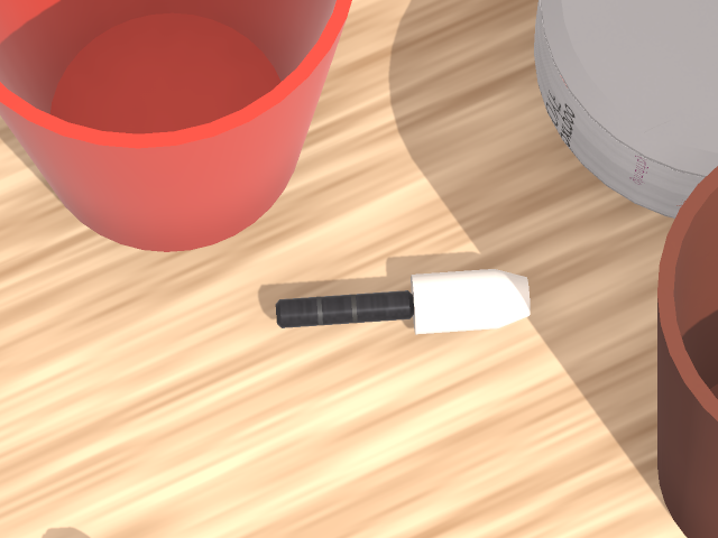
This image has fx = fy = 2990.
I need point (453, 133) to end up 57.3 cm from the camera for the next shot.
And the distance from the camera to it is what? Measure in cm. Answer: about 67.6 cm
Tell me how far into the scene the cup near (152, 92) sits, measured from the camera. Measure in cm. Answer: about 67.5 cm
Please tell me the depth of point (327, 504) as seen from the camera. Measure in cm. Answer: about 64.5 cm
